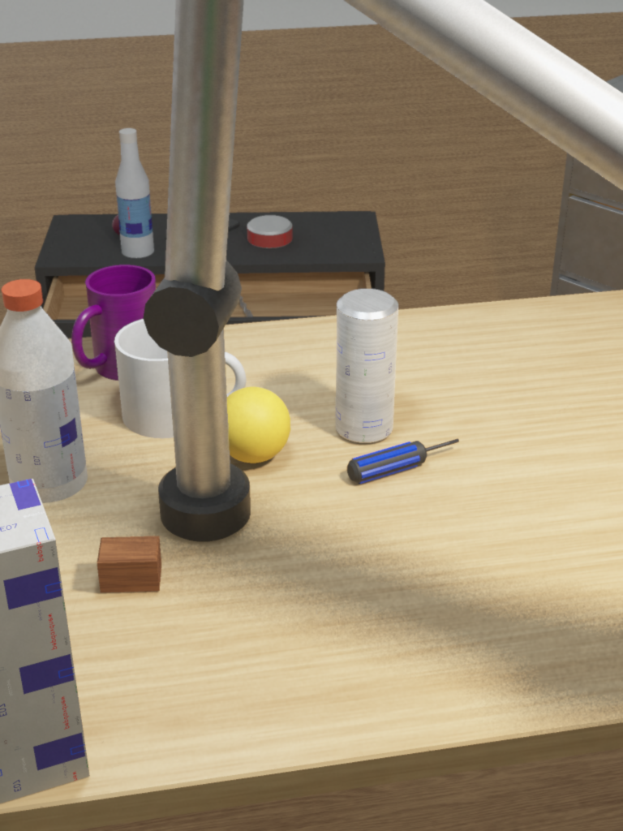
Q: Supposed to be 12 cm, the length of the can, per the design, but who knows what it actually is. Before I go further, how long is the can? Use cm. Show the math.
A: Depth ~ 107.1 cm
Edge pixels: (365, 443), (367, 289)
Apparent size = sqrt((367 - 365)**2 + (443 - 289)**2) = 154 px
Focal length ~ 1210 px
Real size = depth * apparent size / focal length = 107.1 * 154 / 1210 = 13.6 cm
